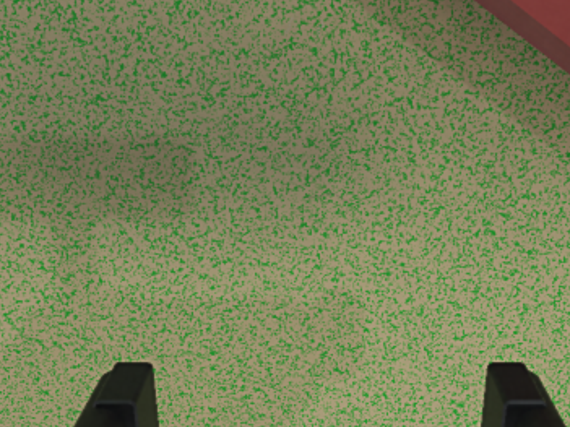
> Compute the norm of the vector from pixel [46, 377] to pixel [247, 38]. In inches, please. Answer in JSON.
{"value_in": 6.5}
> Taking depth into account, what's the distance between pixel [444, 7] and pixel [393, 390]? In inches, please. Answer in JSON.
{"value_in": 6.2}
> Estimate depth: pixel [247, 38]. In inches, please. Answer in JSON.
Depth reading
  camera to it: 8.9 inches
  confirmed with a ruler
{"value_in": 8.9}
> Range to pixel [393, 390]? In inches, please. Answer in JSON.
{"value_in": 10.9}
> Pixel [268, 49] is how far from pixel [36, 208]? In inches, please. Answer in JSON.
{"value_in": 4.2}
